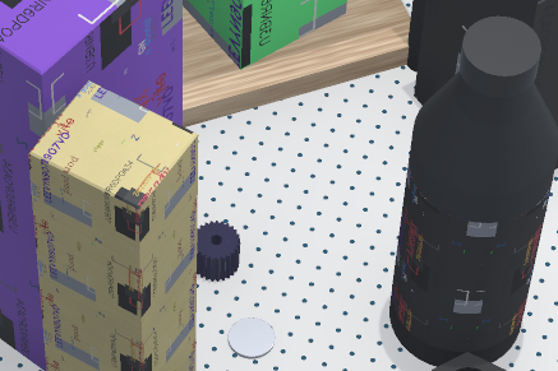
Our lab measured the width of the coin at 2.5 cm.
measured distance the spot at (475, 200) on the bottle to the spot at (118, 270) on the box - 18.9 cm
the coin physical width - 2.5 cm
